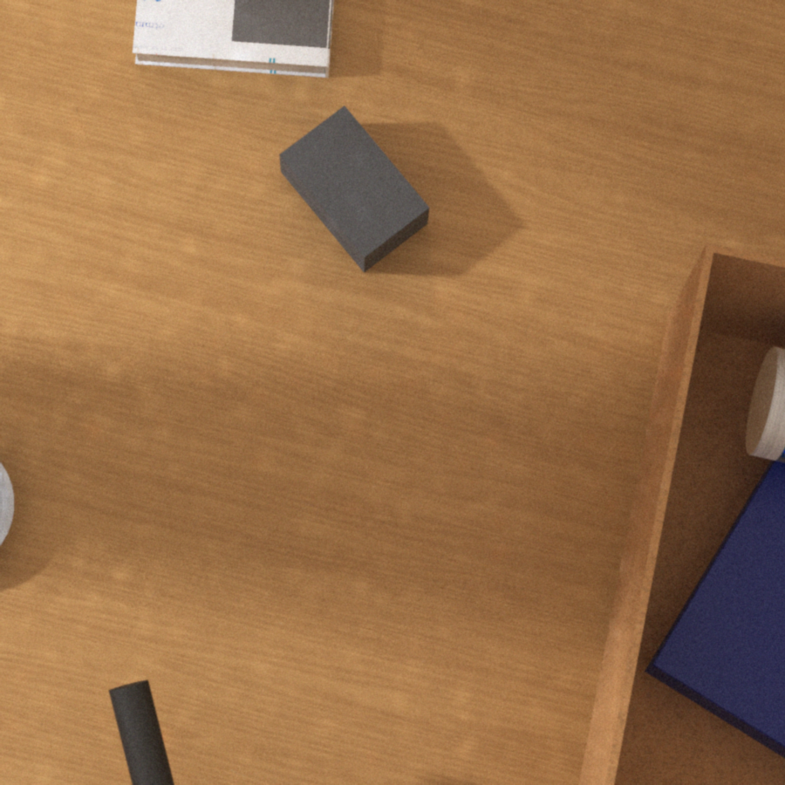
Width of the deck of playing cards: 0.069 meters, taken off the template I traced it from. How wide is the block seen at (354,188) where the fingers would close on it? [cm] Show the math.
Depth ≈ 151.6 cm
Edges: (318, 217), (388, 160)
Size in the image = √((388 − 318)² + (217 − 160)²) = 90 px
Focal length ≈ 2510 px
True size = depth × size in the image ÷ focal length = 151.6 × 90 ÷ 2510 = 5.4 cm
